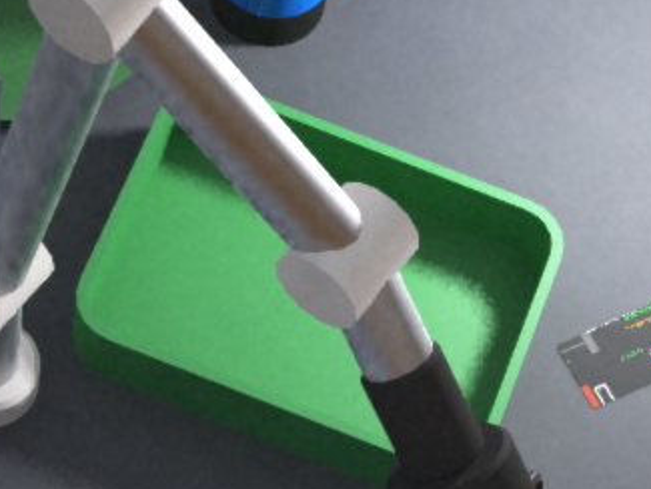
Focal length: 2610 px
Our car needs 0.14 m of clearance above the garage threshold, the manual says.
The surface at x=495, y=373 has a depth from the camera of 1.85 m.
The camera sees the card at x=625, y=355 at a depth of 1.87 m.
